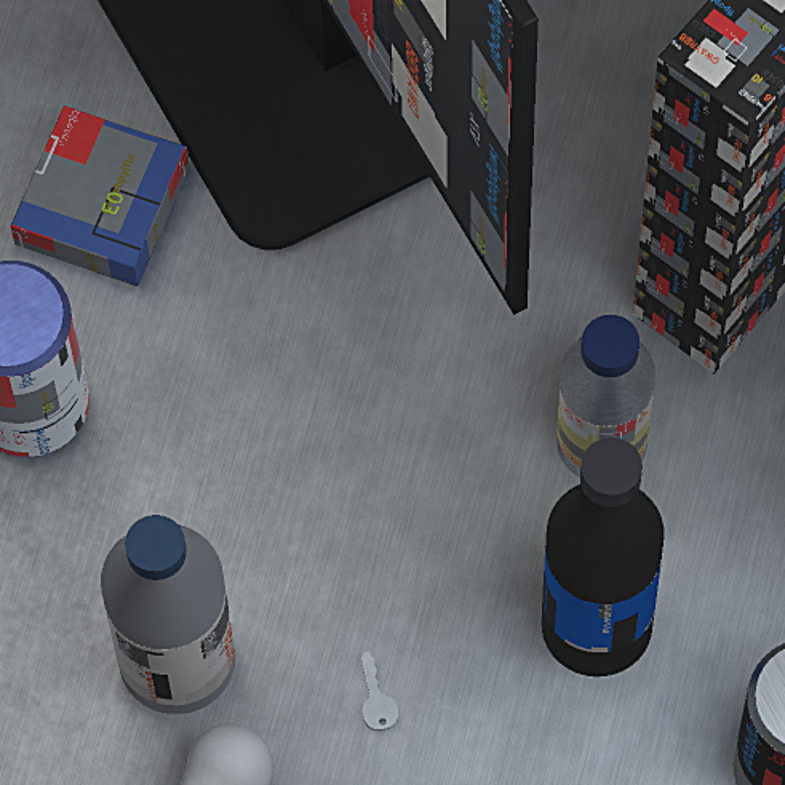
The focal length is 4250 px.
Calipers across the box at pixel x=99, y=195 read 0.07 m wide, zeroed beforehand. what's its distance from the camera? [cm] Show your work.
Real span: about 7.0 cm (as stated)
Edge pixels: (36, 168), (163, 222)
Span in the image = sqrt((163 - 36)^2 + (222 - 168)^2) = 138 px
Distance = focal length * real span / span in the image = 4250 * 7.0 / 138 = 215.6 cm
